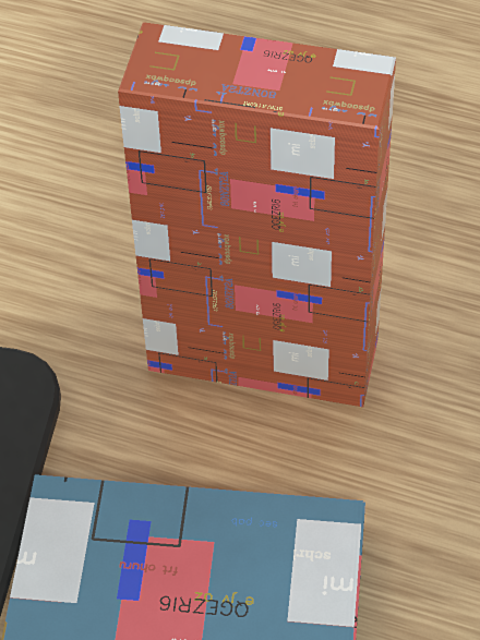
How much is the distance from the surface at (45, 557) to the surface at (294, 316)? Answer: 5.6 inches
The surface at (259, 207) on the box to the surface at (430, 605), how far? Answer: 7.1 inches
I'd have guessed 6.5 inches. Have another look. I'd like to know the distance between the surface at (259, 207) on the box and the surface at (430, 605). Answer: 7.1 inches
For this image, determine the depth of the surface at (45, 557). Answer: 28.8 inches
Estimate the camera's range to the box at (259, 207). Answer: 27.7 inches
